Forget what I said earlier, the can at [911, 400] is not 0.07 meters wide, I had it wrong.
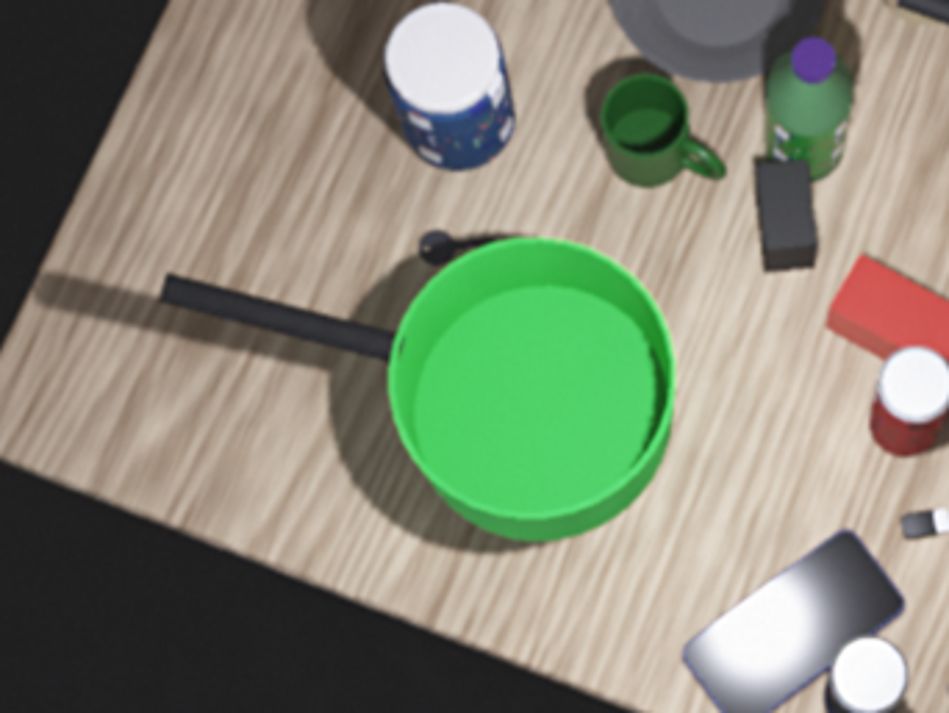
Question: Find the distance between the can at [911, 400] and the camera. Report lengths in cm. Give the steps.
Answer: Physical size ≈ 5.1 cm
Opposite edges: (874, 388), (944, 414)
Size in pixels = √((944 − 874)² + (414 − 388)²) = 75 px
Focal length ≈ 2700 px
Distance = focal length × physical size ÷ size in pixels = 2700 × 5.1 ÷ 75 = 183.6 cm
